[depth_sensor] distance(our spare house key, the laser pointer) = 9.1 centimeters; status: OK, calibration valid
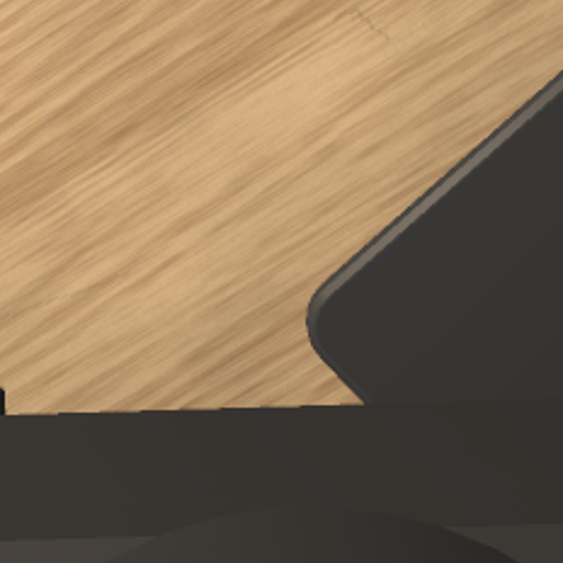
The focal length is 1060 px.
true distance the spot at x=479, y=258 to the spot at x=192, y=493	14.9 centimeters.
